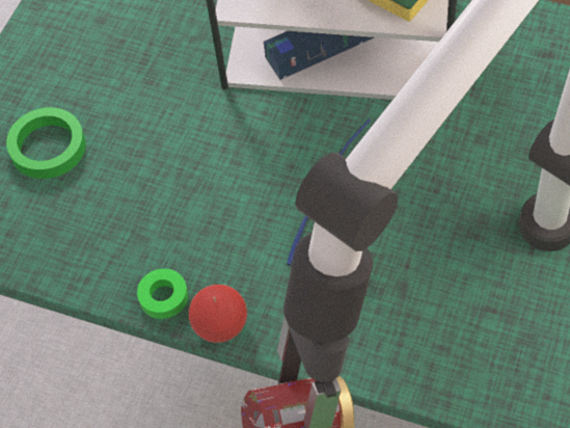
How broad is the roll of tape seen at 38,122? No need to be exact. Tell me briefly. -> The roll of tape seen at 38,122 has a width of 10 centimetres.
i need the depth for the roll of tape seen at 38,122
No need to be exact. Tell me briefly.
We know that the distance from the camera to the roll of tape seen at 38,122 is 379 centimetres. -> The distance from the camera to the roll of tape seen at 38,122 is 379 centimetres.
